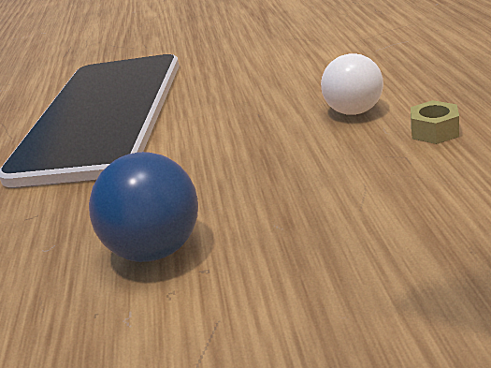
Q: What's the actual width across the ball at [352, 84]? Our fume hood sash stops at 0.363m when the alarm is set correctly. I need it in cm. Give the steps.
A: Depth ≈ 30.0 cm
Endpoints: (330, 106), (374, 62)
Size in the image = √((374 − 330)² + (106 − 62)²) = 62 px
Focal length ≈ 640 px
True size = depth × size in the image ÷ focal length = 30.0 × 62 ÷ 640 = 2.9 cm
